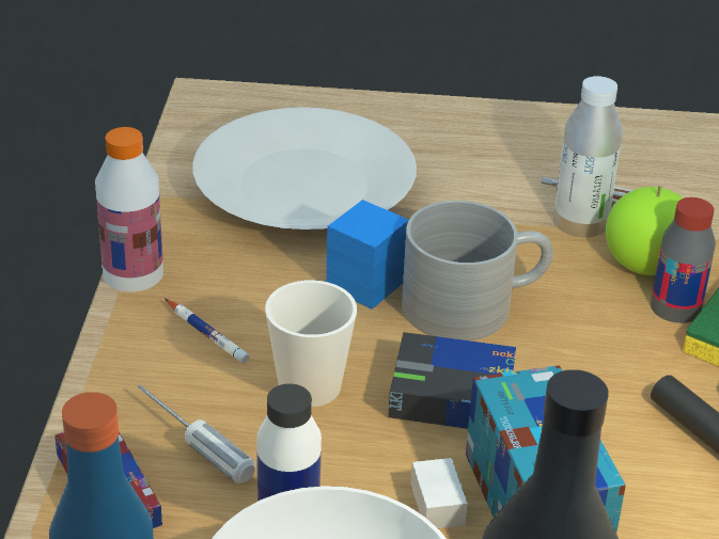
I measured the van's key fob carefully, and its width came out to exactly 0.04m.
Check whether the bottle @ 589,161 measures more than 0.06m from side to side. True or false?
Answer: false
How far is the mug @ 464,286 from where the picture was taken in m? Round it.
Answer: 1.2m
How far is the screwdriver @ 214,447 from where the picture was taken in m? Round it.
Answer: 1.09m
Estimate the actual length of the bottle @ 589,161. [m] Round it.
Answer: 0.15m
